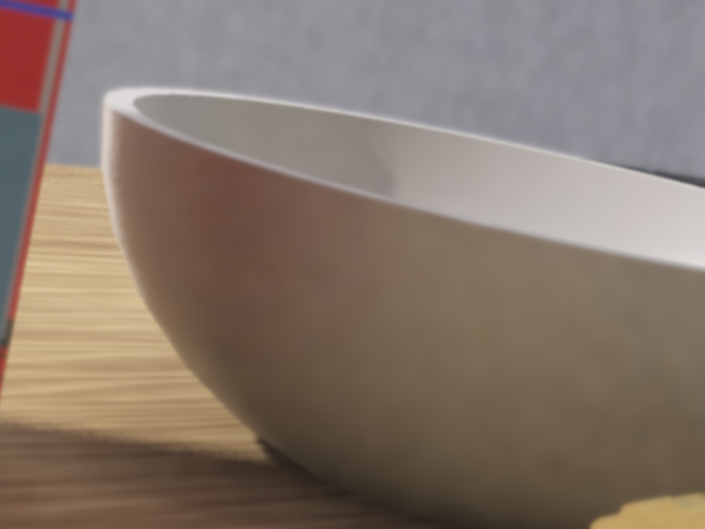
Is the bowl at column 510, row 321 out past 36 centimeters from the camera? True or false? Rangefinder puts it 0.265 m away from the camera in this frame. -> False
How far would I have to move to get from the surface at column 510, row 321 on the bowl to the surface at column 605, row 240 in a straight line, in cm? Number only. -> 11
